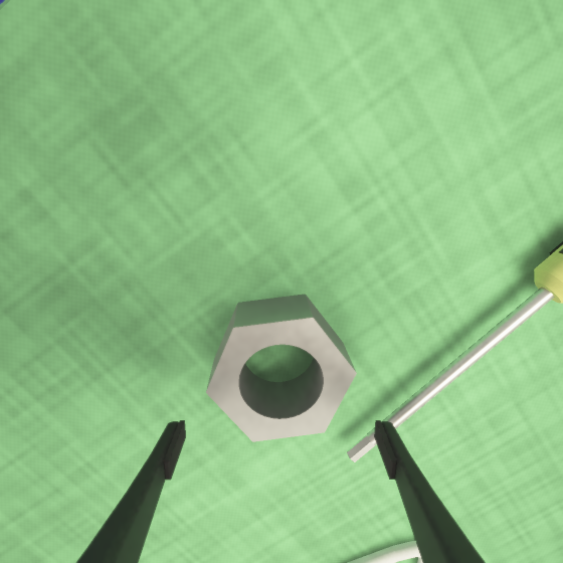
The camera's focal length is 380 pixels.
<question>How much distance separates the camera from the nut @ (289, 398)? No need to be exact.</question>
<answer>13 cm</answer>
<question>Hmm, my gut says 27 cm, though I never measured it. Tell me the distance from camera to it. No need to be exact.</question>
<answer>13 cm</answer>
